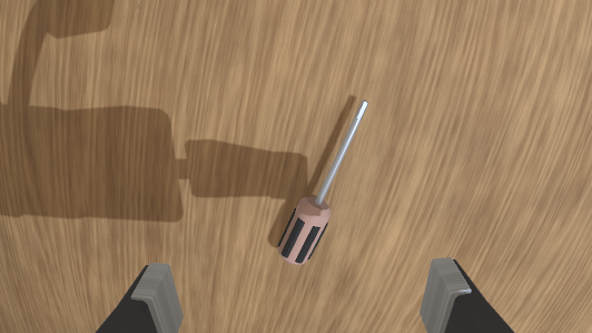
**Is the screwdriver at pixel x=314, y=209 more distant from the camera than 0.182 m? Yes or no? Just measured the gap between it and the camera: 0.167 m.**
No.

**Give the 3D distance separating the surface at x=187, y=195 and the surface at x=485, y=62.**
Approximately 0.17 m.

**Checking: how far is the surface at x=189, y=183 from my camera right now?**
Approximately 0.182 m.

